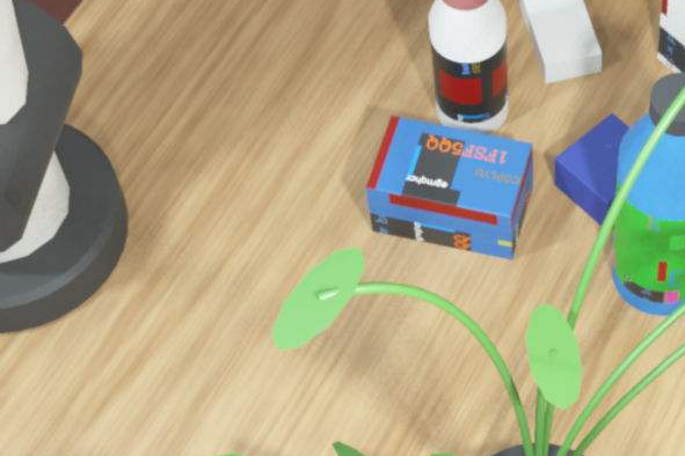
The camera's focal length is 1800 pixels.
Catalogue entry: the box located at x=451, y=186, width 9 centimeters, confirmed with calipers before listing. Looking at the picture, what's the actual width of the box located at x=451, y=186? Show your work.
Physical size ≈ 9.0 cm, as given
There's nothing to calculate: the width is 9.0 cm.
